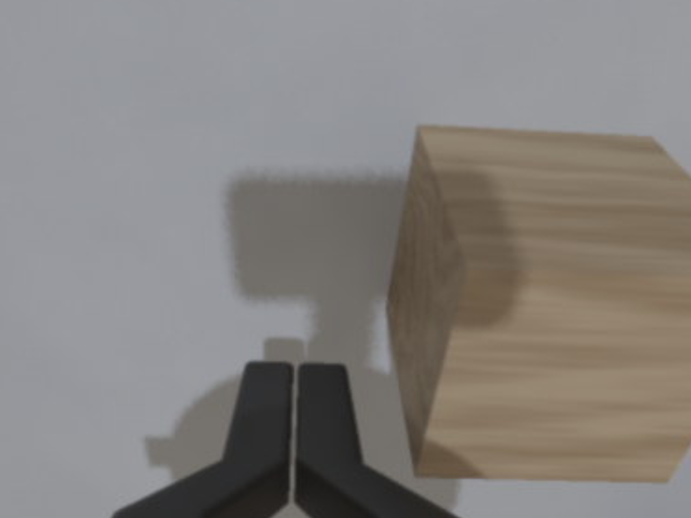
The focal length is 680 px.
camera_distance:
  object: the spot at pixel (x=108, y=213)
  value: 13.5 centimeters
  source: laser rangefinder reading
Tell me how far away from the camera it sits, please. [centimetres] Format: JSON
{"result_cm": 13.5}
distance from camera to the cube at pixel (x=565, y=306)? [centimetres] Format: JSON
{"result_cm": 9.7}
